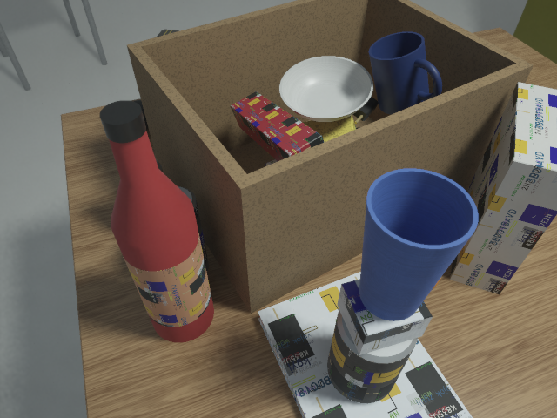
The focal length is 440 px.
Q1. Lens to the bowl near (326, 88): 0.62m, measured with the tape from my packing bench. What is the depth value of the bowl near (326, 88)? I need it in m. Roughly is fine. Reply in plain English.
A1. No need to estimate: it's 0.62m.

